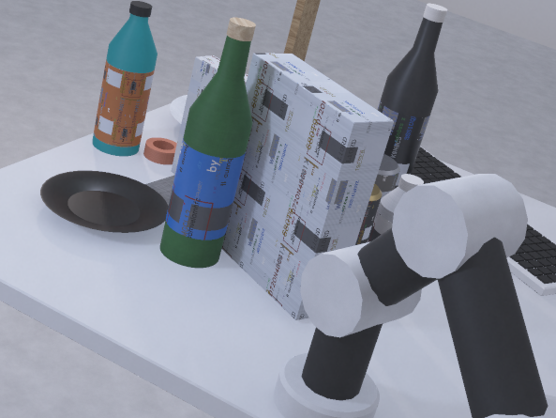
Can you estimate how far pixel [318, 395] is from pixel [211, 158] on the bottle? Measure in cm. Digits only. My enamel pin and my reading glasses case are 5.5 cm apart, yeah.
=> 31.9
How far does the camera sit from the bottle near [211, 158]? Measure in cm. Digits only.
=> 118.1
